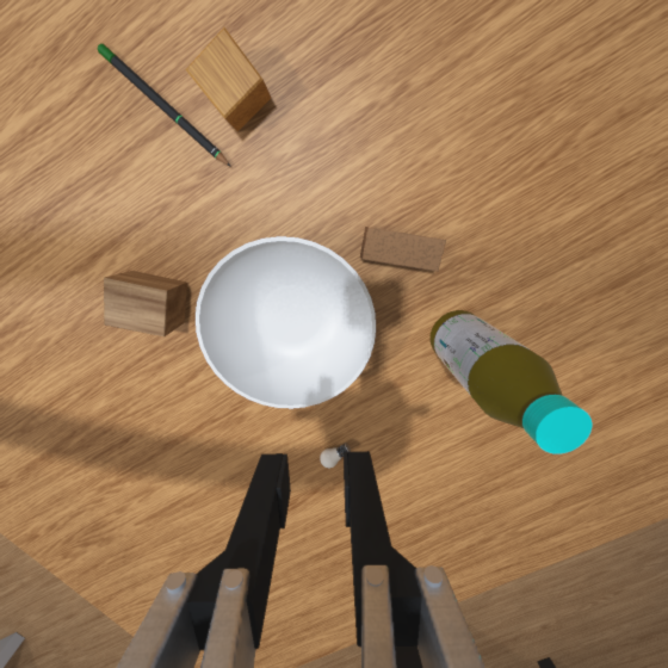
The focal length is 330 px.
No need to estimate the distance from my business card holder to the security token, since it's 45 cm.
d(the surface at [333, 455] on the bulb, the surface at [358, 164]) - 28 cm
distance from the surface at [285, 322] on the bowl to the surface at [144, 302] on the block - 12 cm
